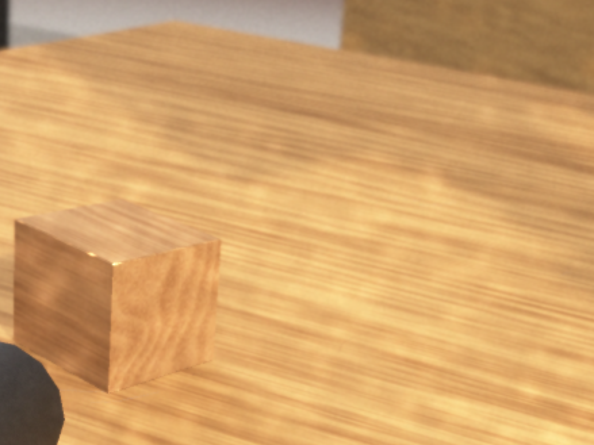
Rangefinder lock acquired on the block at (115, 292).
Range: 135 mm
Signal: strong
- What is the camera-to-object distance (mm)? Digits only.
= 135
